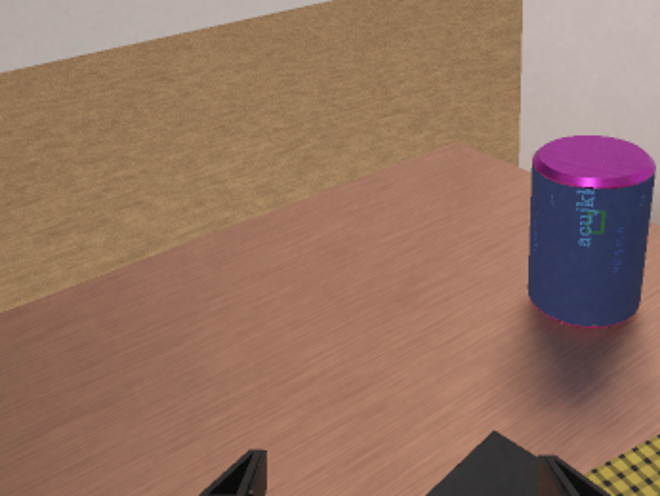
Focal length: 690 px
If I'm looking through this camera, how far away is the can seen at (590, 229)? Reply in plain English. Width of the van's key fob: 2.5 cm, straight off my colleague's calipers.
The camera is 41.4 cm from the can seen at (590, 229).

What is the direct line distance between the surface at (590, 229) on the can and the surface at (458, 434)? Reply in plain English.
I get 14.3 cm.

